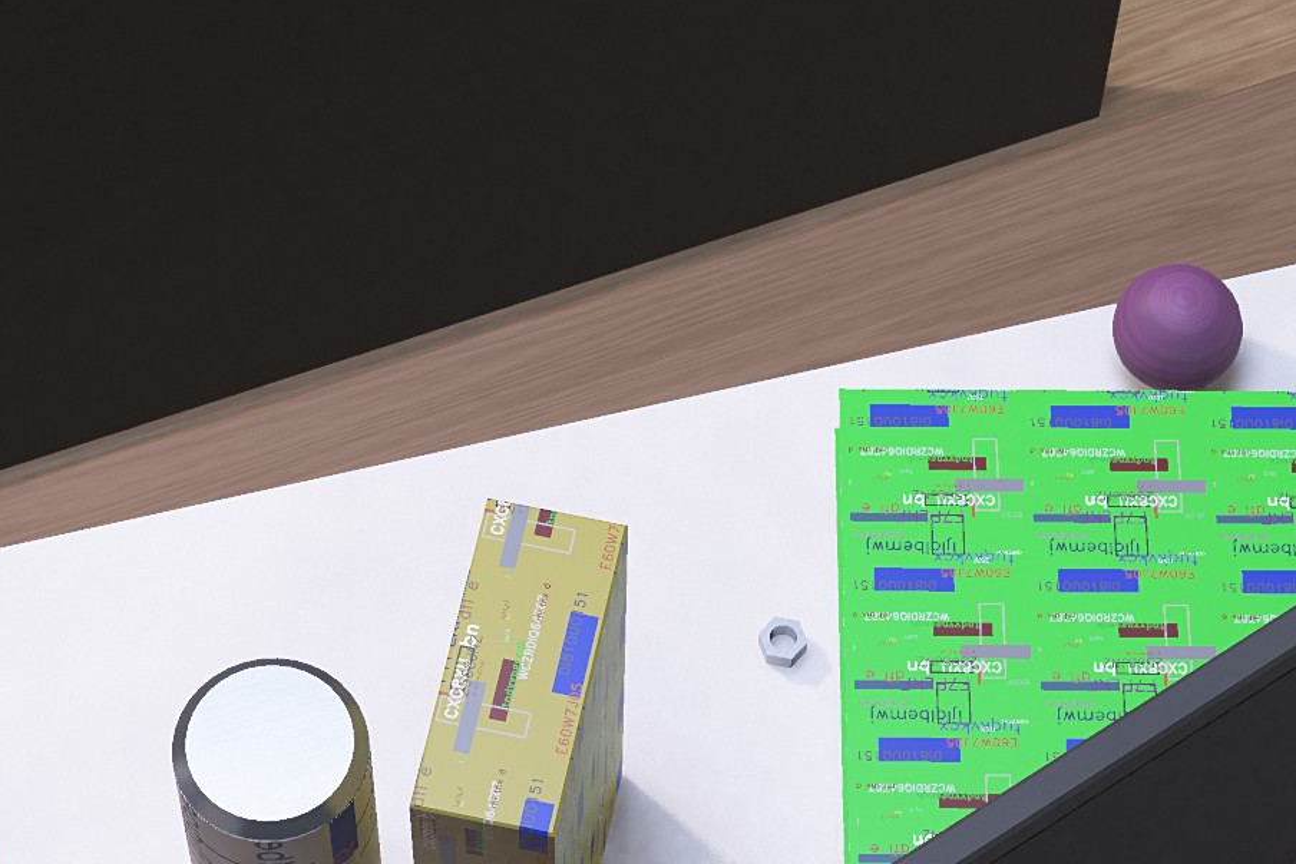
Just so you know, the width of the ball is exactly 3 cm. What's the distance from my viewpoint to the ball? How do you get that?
Actual size ≈ 3.0 cm (your figure)
Endpoints: (1113, 327), (1242, 327)
Size in pixels = 1242 − 1113 = 129 px
Focal length ≈ 4730 px
Distance = focal length × actual size / size in pixels = 4730 × 3.0 / 129 = 110.0 cm
